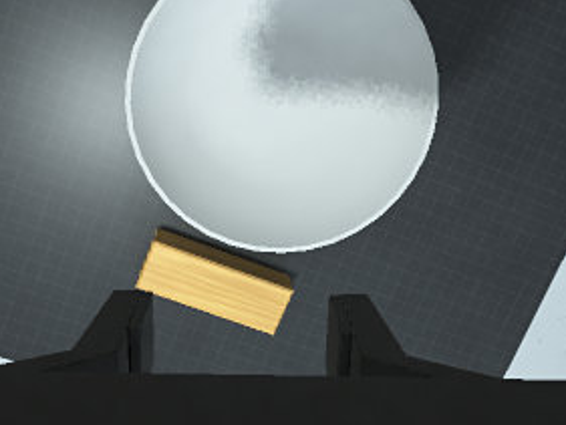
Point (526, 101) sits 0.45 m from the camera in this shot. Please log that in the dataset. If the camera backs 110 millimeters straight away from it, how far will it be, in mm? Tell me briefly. Going by the figure you gave, it's 560 millimeters.
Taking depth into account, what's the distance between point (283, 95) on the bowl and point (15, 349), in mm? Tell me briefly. 279 millimeters
